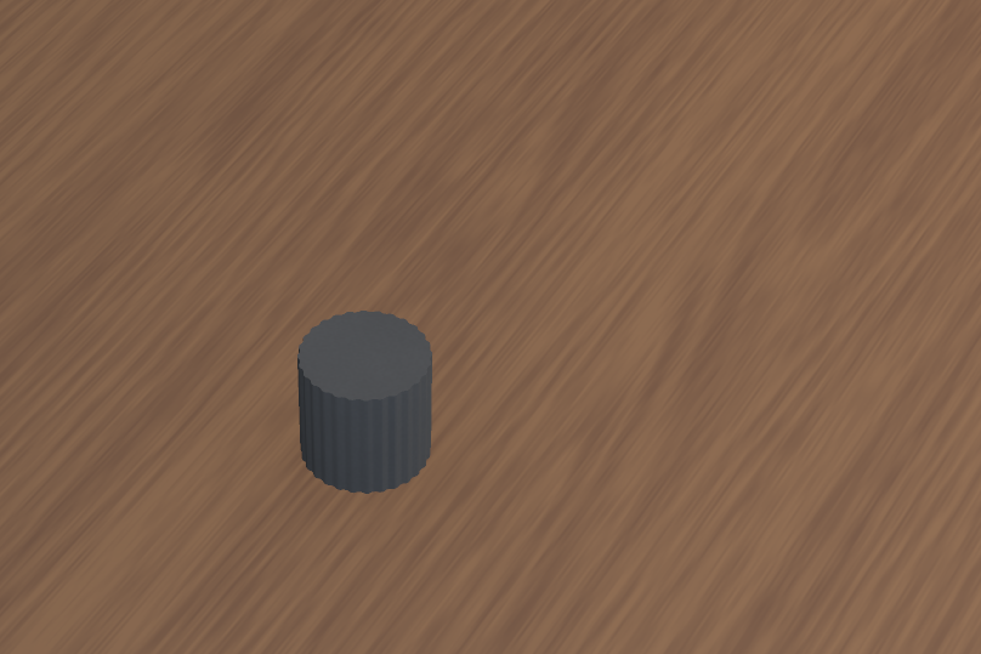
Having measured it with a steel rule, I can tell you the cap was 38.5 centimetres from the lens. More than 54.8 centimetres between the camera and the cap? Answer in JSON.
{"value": false}
